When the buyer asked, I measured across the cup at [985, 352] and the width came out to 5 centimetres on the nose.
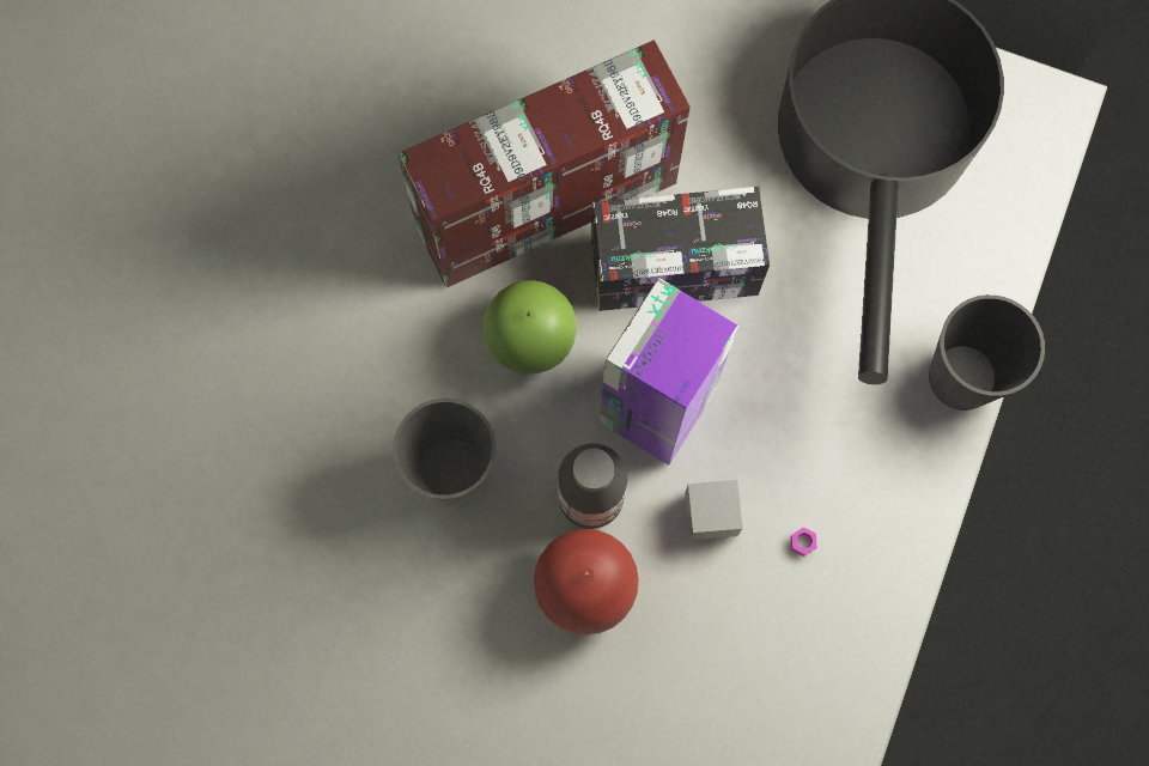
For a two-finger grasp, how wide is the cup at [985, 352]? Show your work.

Real size ≈ 5.0 cm (from the question)
So the width is 5.0 cm.
